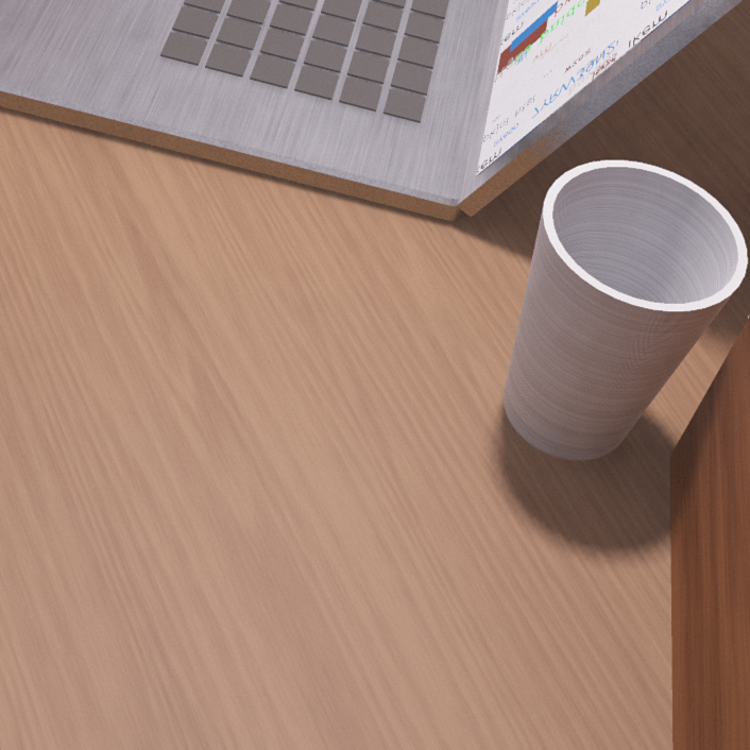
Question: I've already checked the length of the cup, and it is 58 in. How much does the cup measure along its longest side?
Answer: Roughly 4.1 in. The 58 in figure must have the wrong number or unit.

